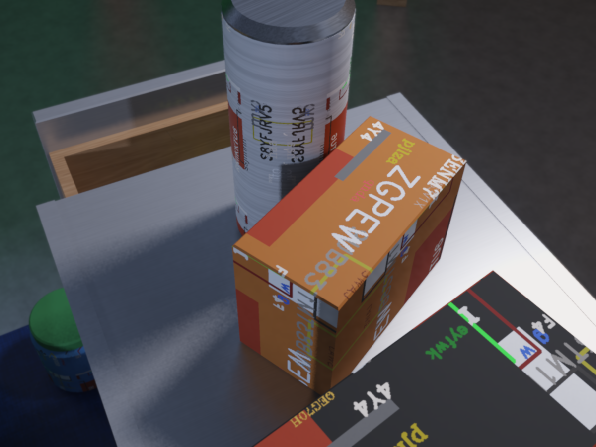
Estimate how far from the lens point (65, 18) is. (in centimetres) roughly 299 cm
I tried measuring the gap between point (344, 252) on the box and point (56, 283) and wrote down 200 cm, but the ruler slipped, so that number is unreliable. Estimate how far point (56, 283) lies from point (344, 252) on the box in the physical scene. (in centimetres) roughly 194 cm
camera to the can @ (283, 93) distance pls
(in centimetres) roughly 28 cm
